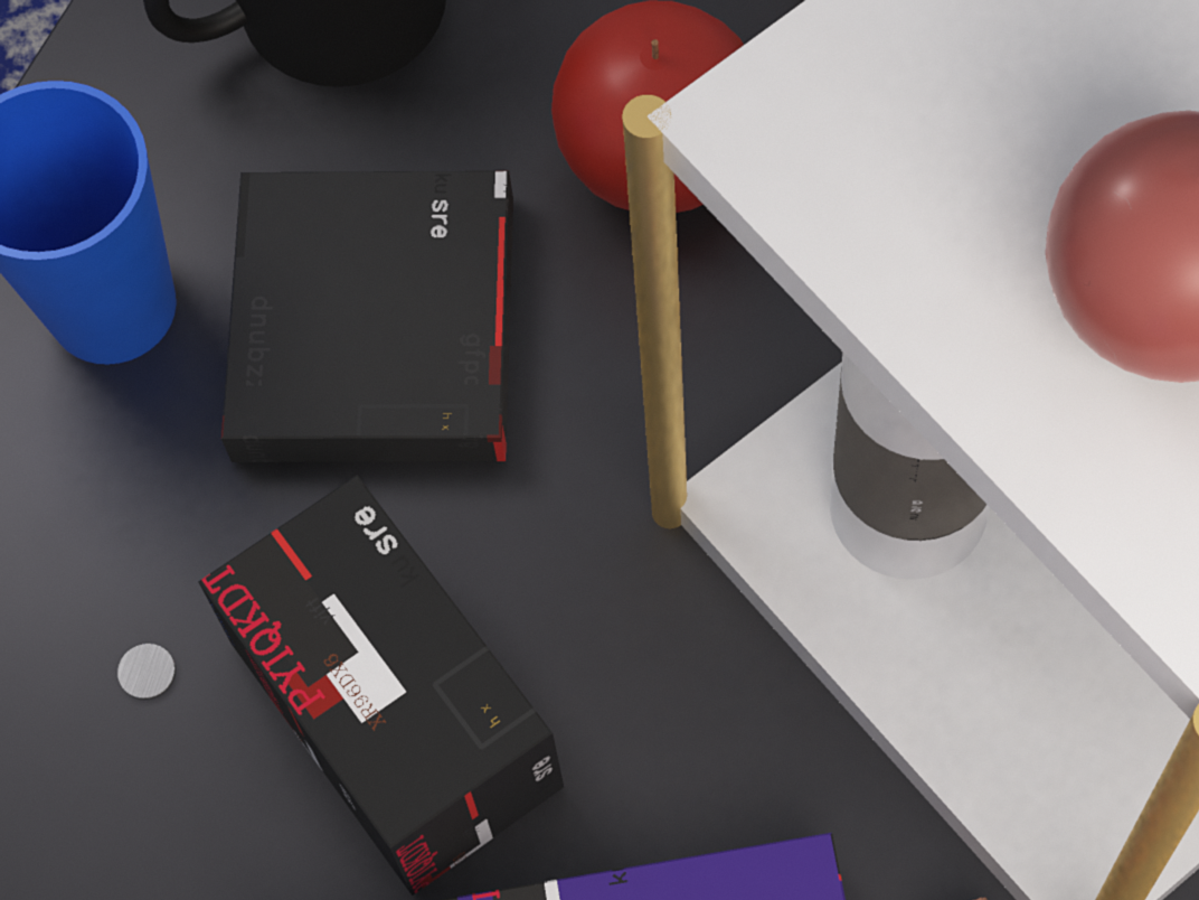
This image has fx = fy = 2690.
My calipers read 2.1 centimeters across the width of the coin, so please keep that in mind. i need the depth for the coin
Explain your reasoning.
True size ≈ 2.1 cm (from the question)
Opposite edges: (117, 671), (175, 671)
Size in the image = 175 - 117 = 58 px
Distance = focal length · true size / size in the image = 2690 · 2.1 / 58 = 97.4 cm
